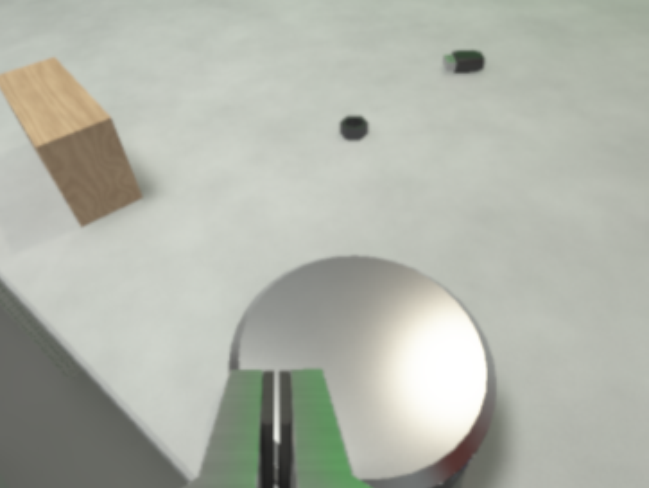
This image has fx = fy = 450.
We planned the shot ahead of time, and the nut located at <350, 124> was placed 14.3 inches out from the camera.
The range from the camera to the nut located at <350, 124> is 14.3 inches.
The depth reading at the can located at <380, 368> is 6.9 inches.
